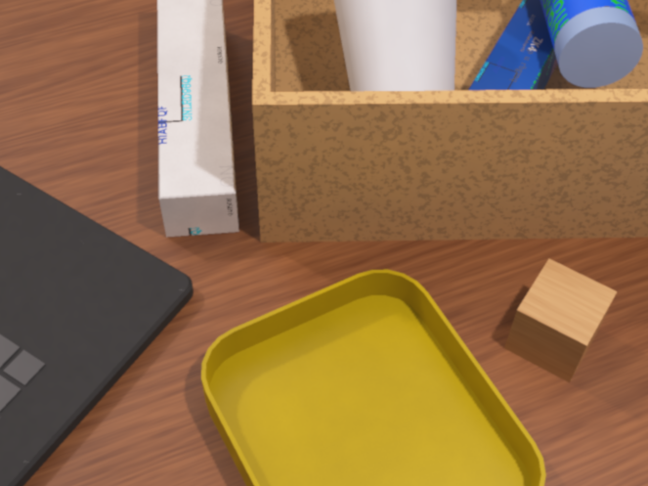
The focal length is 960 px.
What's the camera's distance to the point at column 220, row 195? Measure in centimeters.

I'd estimate 57.2 cm.

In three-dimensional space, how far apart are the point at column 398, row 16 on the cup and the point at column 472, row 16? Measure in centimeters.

Somewhere around 17.5 cm.

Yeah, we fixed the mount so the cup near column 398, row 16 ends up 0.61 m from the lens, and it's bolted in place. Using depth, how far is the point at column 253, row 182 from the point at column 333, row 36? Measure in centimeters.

Straight line: 15.9 cm.

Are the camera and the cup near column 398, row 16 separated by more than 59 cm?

yep

